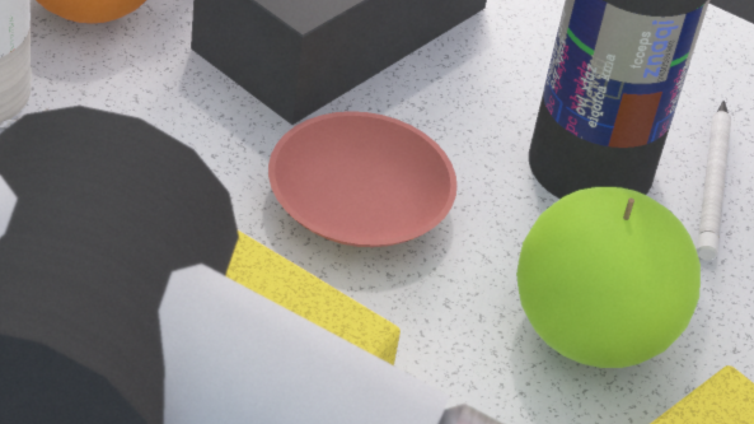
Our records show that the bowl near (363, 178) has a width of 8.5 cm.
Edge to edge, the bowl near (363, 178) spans 8.5 cm.
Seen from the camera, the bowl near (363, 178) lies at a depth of 82.4 cm.
